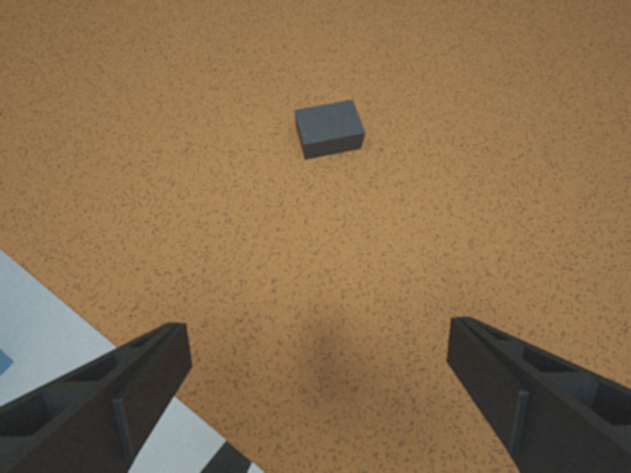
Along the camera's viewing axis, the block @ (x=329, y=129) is 251 mm out.
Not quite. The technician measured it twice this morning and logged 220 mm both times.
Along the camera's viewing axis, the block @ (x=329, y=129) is 220 mm out.
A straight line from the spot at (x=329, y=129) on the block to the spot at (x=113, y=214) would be 179 mm long.
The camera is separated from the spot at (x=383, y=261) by 204 mm.
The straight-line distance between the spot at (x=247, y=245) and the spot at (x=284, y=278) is 38 mm.
